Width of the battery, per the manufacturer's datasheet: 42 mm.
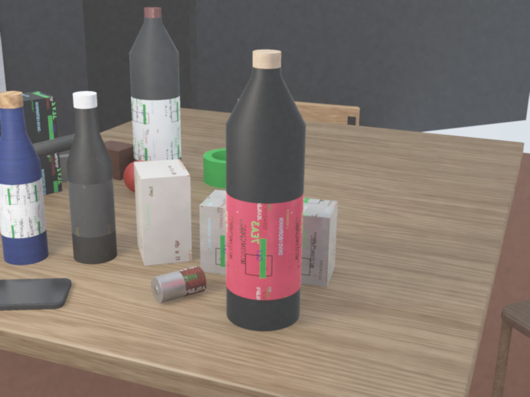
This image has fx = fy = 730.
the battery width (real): 42 mm
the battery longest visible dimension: 89 mm
